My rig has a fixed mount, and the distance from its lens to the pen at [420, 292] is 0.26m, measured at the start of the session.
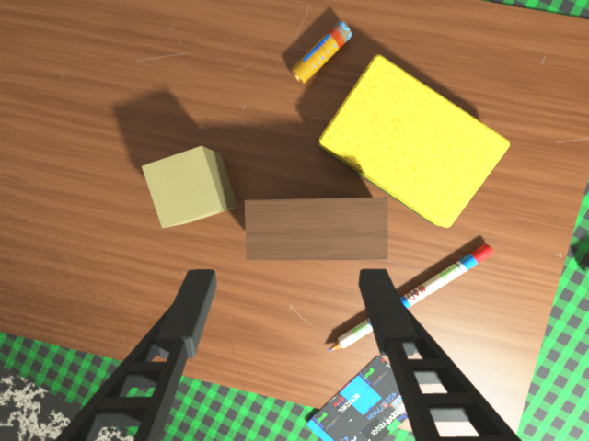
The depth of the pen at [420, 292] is 0.26m.
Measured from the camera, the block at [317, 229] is 0.217m away.
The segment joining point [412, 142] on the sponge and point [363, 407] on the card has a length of 0.22m.
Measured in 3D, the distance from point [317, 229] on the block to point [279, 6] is 0.183m.
